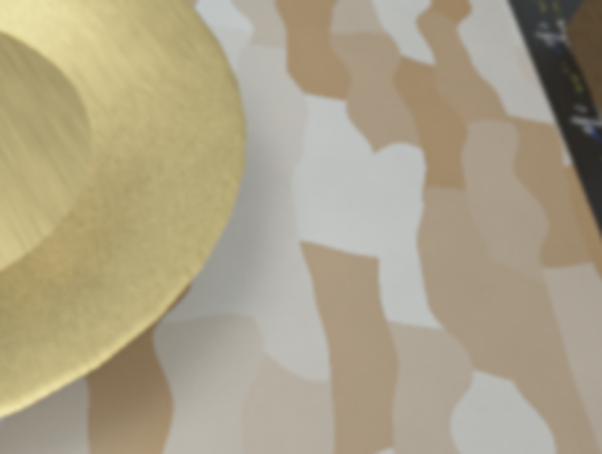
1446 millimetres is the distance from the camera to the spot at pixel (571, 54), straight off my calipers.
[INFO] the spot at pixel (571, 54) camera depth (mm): 1446
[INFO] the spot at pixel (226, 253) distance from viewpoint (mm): 146
